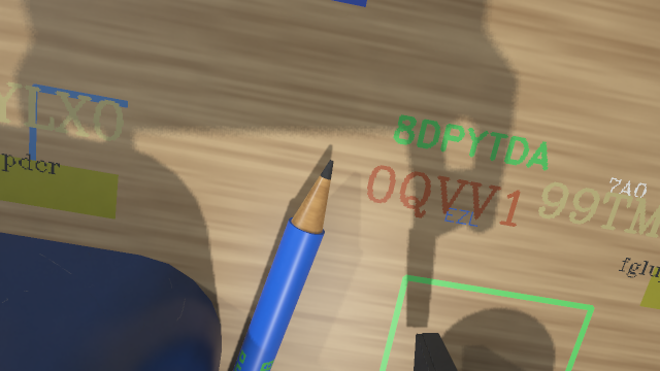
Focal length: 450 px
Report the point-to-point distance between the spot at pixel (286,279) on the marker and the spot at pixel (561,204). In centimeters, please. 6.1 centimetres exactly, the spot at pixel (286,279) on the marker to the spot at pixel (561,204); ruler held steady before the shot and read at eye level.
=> 6.1
